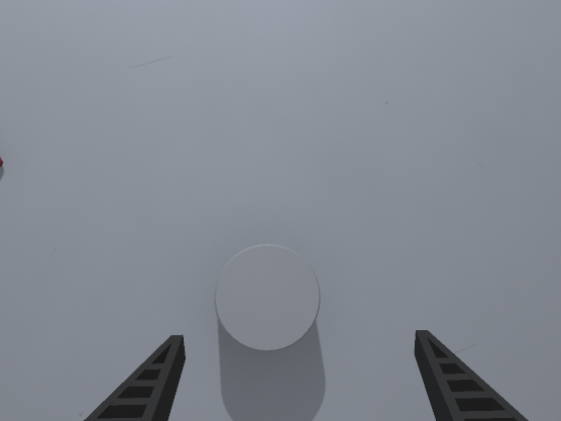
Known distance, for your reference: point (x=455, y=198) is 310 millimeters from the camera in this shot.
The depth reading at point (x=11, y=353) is 276 millimeters.
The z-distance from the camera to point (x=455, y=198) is 310 millimeters.
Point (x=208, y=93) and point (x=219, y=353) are 147 millimeters apart.
